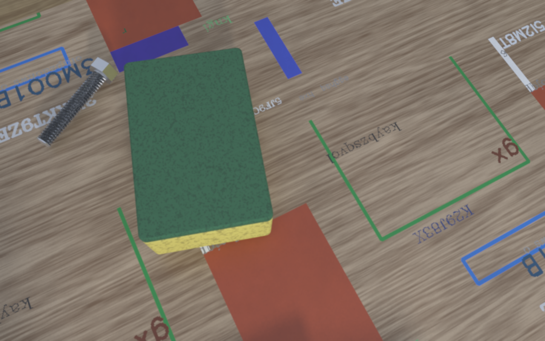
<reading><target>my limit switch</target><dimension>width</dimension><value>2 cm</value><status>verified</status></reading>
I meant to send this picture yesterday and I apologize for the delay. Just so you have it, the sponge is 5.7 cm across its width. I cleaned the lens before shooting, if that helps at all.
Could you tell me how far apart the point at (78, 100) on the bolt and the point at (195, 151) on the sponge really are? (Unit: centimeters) ~8.1 cm
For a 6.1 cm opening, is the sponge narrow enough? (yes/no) yes
